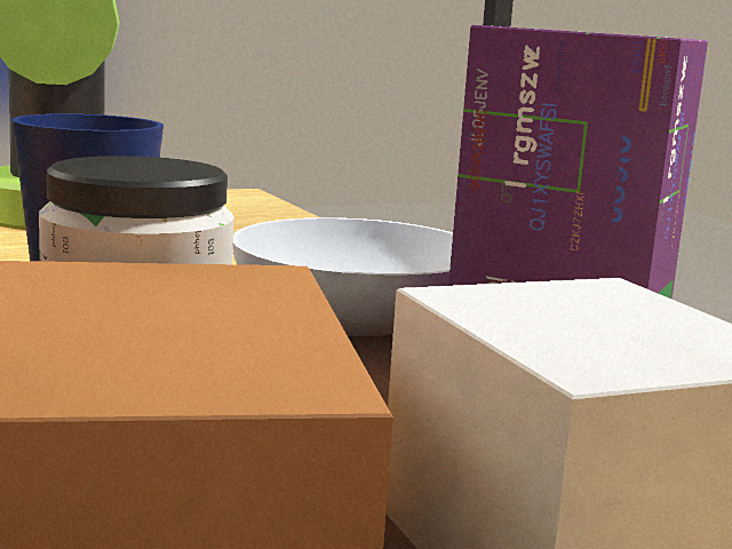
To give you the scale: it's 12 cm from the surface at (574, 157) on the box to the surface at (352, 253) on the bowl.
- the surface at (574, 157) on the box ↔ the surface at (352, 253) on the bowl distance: 12 cm
